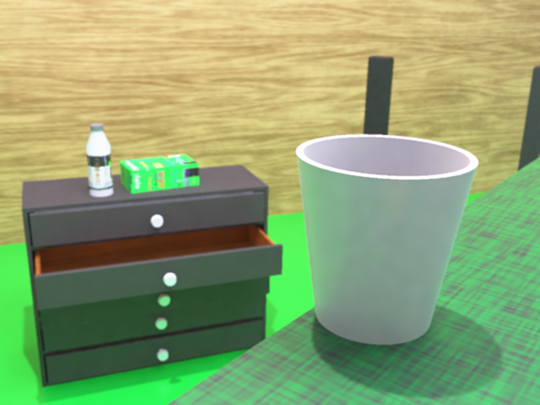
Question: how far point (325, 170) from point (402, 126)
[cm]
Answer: 264.2 cm

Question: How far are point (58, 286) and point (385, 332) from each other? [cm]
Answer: 112 cm

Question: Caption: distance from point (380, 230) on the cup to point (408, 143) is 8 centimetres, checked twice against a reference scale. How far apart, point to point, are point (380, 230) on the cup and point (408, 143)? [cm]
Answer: 8 cm

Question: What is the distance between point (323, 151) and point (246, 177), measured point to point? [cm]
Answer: 130.6 cm

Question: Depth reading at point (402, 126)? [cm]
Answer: 282.2 cm

